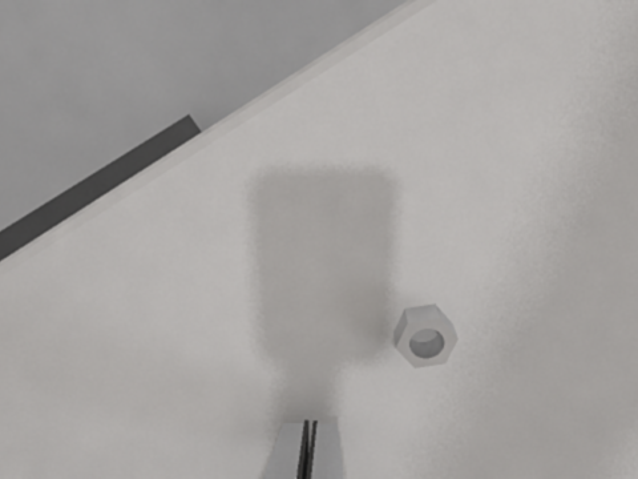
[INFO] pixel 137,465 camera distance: 15 centimetres
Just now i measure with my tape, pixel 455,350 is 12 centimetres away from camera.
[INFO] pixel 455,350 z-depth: 12 centimetres
